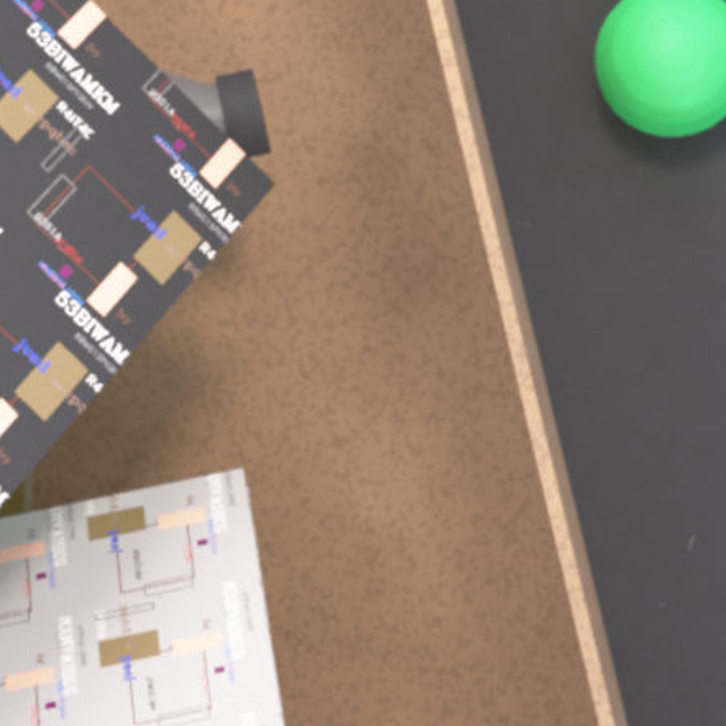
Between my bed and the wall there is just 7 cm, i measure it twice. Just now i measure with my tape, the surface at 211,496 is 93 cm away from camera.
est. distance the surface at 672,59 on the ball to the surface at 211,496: 23 cm
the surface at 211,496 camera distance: 93 cm
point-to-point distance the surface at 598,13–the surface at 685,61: 7 cm
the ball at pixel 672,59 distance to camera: 99 cm
